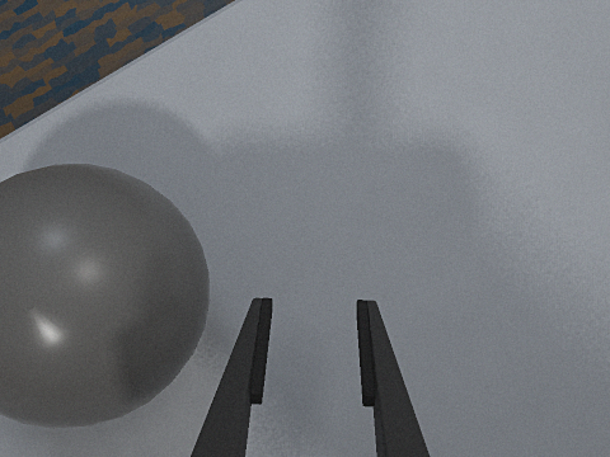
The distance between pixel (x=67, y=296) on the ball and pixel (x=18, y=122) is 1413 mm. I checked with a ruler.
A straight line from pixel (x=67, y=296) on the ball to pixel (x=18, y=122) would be 1413 mm long.
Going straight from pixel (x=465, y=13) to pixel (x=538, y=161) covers 76 mm.
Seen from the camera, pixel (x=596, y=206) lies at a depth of 284 mm.
